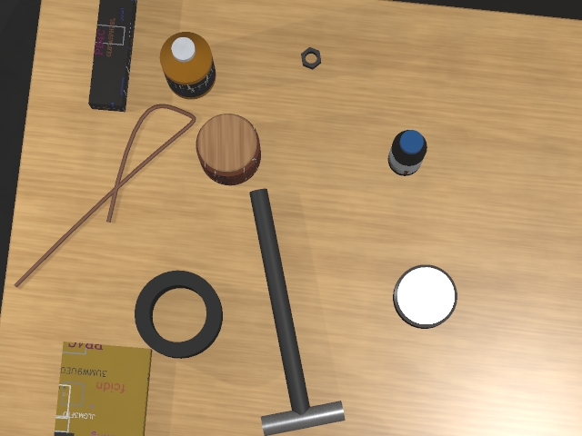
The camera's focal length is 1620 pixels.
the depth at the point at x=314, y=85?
Roughly 2.24 metres.
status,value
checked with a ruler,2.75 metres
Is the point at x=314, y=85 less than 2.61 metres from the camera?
No.
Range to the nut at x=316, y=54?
Roughly 2.74 metres.
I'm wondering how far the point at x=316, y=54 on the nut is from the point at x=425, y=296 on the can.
Roughly 0.45 metres.
